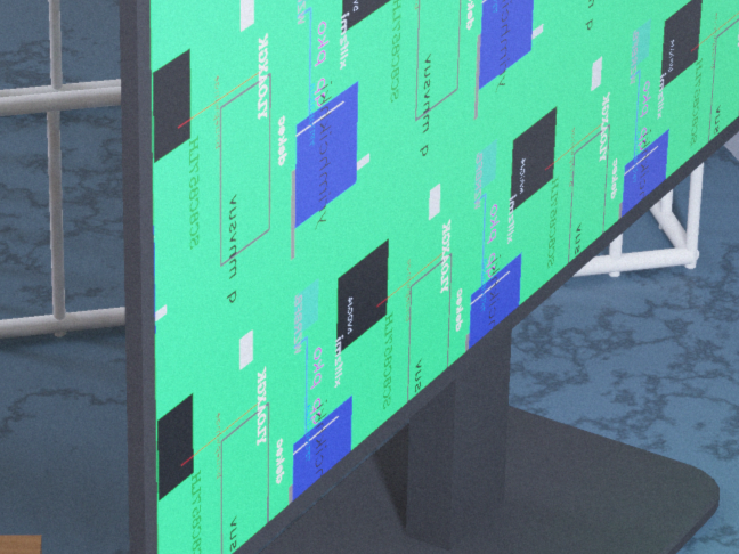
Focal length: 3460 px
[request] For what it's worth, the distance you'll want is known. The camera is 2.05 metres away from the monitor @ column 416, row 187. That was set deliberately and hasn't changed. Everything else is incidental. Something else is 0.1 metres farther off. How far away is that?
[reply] It works out to 2.15 metres.
